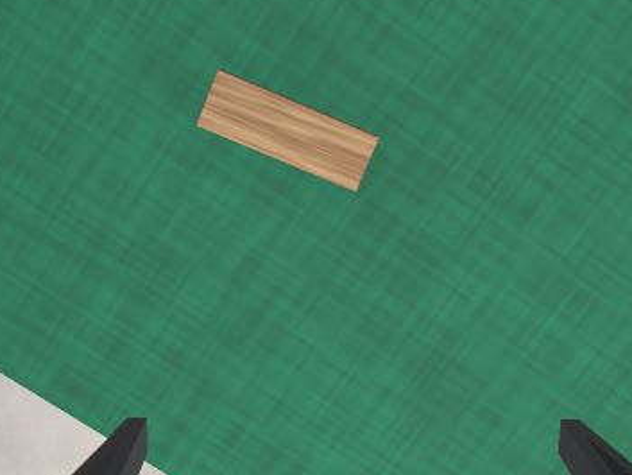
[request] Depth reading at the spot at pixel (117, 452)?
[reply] 14.8 centimetres.
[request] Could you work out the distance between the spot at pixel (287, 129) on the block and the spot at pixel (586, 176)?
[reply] 13.2 centimetres.
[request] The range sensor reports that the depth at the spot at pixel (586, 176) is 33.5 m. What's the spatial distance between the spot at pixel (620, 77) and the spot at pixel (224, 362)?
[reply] 21.4 centimetres.
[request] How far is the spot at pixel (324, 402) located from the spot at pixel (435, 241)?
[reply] 9.1 centimetres.
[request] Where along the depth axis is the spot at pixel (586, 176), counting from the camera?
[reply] It looks closer to 33.5 centimetres, so I'd double-check that 33.5 m.
